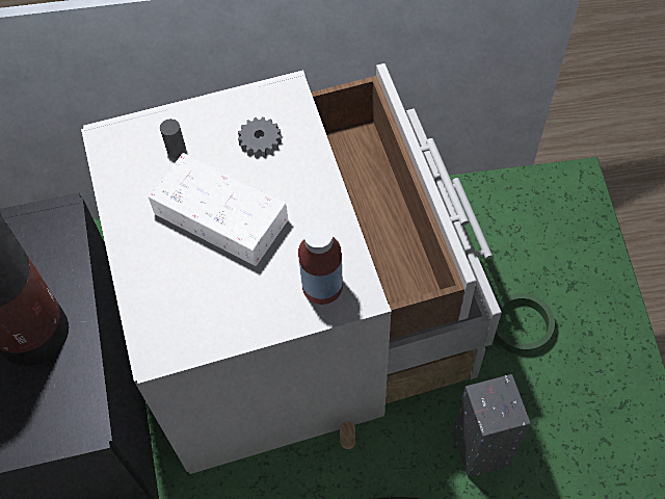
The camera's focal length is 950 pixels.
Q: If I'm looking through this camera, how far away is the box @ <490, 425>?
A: 1192mm
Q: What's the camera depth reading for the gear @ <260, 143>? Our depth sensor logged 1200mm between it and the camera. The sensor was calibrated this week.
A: 1200mm
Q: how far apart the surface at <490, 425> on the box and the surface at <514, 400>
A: 47mm
